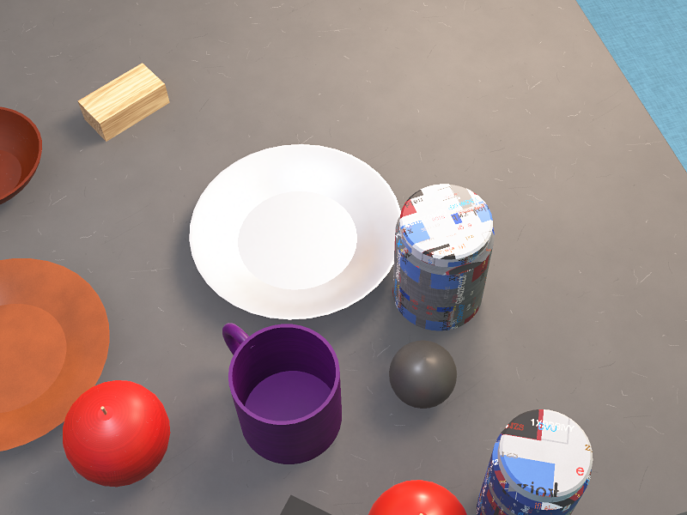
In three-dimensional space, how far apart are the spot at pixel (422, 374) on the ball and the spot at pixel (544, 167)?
I get 11.6 inches.
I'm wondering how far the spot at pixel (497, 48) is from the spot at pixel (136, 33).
I get 15.9 inches.
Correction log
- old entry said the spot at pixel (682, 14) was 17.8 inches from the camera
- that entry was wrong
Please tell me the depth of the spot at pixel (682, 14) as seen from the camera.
It's about 85.6 inches away.
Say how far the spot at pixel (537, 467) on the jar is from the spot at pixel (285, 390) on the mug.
Roughly 10 inches in a straight line.
